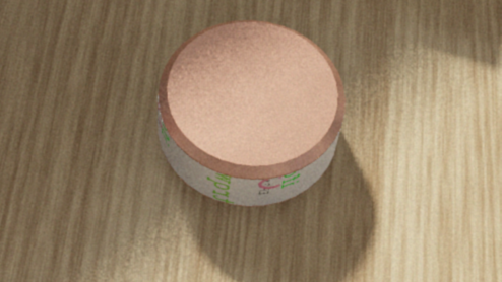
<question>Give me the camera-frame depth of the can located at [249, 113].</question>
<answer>About 52.7 cm.</answer>
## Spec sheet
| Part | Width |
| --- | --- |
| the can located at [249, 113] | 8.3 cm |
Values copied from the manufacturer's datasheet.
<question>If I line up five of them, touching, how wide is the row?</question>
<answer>That comes to 41.5 cm.</answer>
